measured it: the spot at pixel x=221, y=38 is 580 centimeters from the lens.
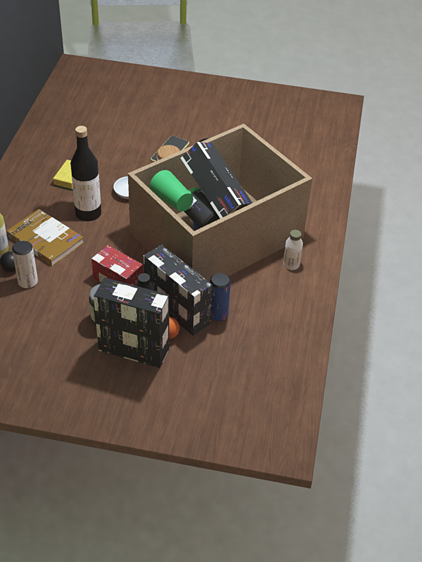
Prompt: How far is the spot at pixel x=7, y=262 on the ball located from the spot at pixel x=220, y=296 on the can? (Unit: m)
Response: 0.73

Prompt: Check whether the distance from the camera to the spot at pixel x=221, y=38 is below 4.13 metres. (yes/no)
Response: no

